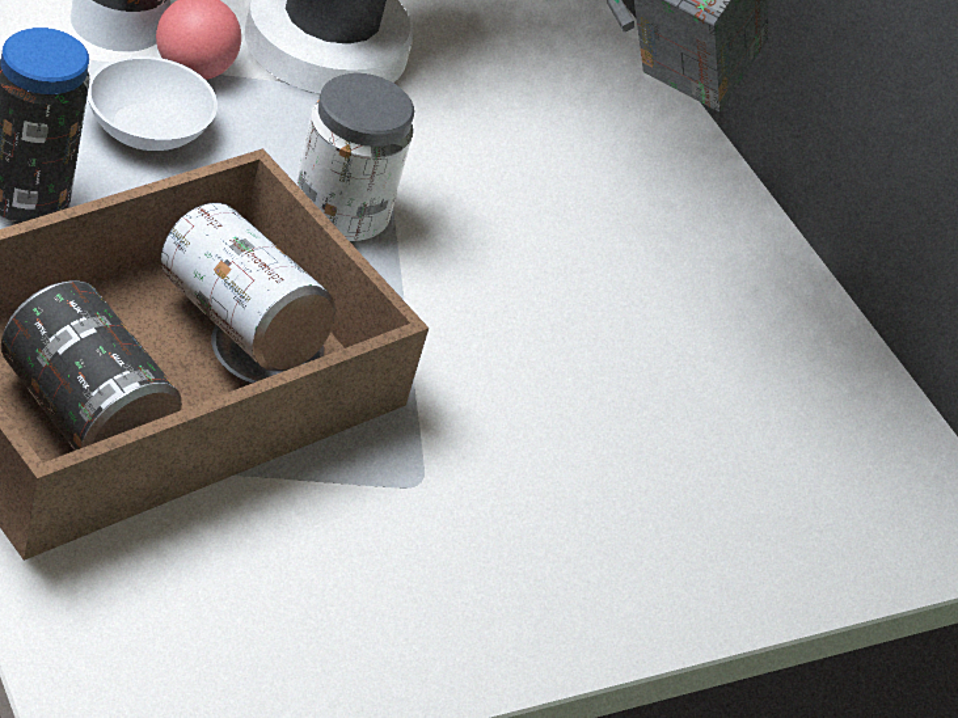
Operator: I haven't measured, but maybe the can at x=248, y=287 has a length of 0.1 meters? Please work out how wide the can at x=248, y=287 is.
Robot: 0.06 meters
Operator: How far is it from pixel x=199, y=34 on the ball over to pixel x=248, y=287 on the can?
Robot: 0.31 meters
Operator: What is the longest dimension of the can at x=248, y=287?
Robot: 0.13 meters
